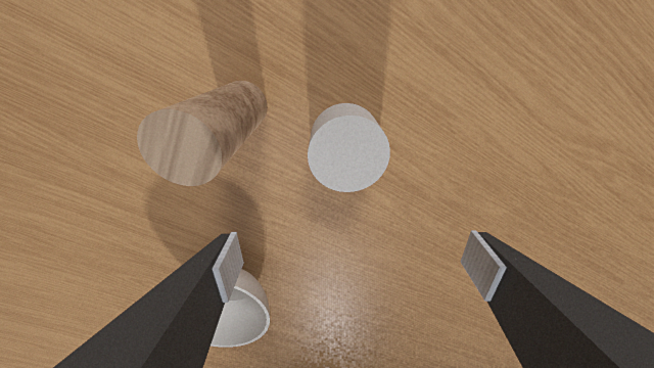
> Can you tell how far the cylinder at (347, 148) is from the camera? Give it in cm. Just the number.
15.1
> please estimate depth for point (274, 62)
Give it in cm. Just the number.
15.9
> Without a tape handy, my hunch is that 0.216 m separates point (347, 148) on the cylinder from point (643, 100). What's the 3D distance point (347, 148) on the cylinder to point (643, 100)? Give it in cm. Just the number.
21.2
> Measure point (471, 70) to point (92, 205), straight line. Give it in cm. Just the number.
31.5
